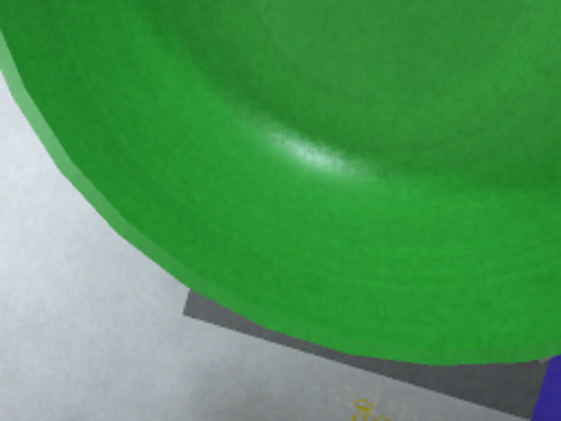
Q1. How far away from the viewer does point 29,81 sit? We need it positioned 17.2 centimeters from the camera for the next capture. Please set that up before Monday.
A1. 15.8 centimeters

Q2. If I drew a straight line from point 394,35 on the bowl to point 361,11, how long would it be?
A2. 1.1 centimeters

